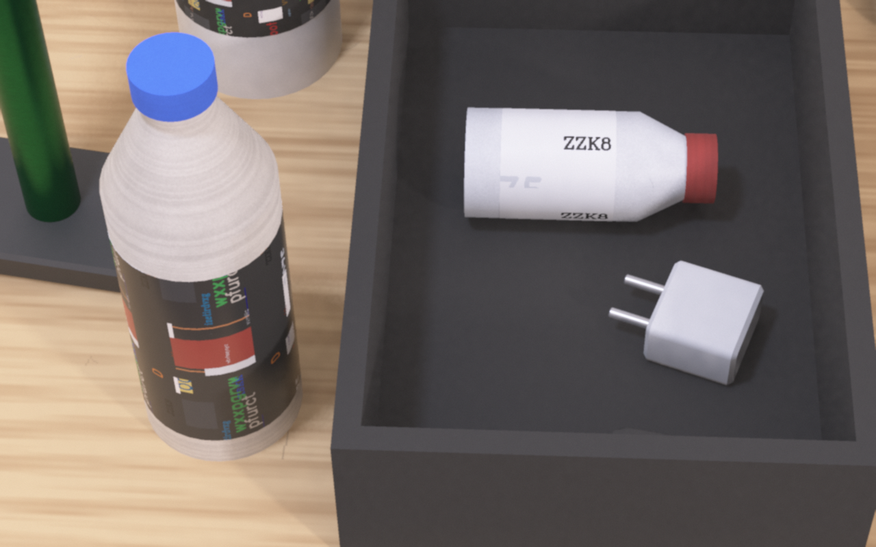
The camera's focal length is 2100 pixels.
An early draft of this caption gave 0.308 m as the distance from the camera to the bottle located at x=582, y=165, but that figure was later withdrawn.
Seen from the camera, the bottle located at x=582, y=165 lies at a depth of 0.884 m.
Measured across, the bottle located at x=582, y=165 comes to 0.047 m.
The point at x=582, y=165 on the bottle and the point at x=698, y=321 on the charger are 0.084 m apart.
